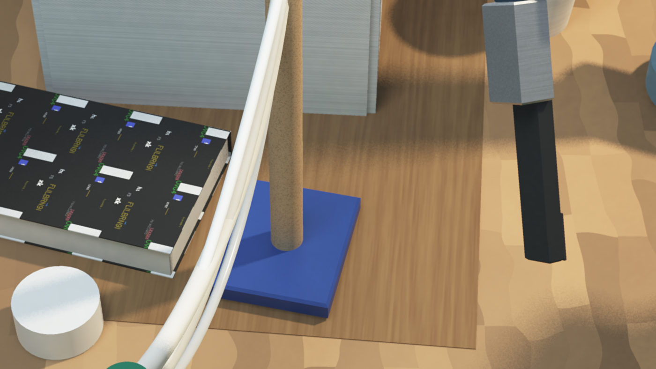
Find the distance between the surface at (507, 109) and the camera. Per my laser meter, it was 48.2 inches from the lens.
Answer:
48.2 inches
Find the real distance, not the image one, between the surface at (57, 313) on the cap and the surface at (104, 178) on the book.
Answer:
5 inches
